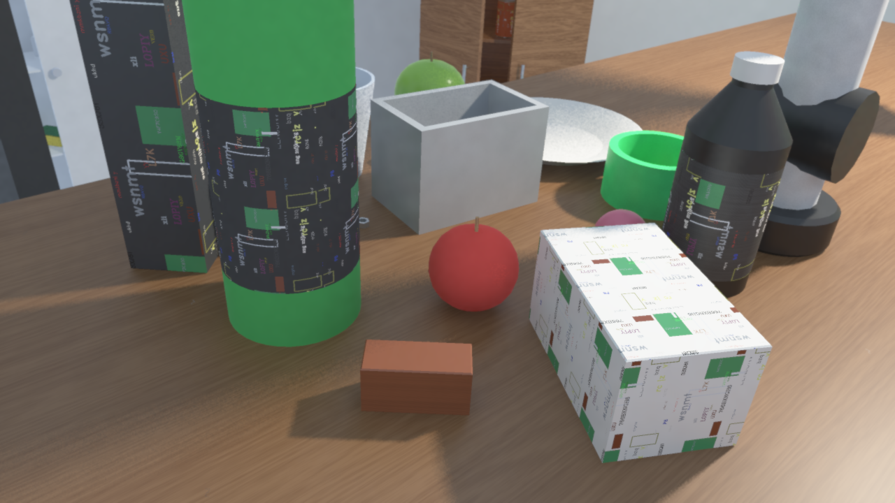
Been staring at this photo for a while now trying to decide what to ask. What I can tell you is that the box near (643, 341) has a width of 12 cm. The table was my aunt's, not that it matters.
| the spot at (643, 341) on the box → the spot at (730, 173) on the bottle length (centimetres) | 17.1 |
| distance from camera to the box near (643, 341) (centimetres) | 33.2 |
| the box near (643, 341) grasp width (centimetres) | 12 |
